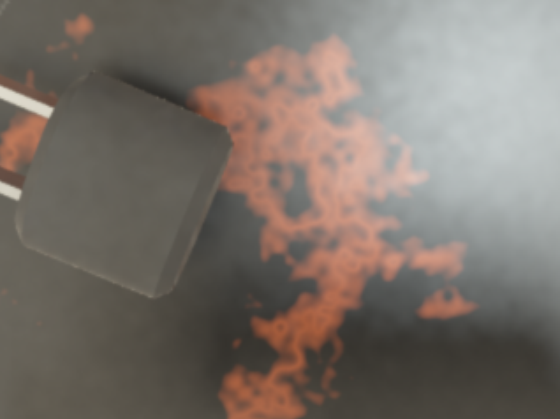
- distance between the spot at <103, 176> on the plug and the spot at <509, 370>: 2.8 inches
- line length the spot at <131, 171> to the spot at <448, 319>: 2.2 inches
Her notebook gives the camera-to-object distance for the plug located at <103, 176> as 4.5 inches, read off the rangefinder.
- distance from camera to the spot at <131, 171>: 4.5 inches
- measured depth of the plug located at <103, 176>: 4.5 inches
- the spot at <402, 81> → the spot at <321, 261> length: 1.2 inches
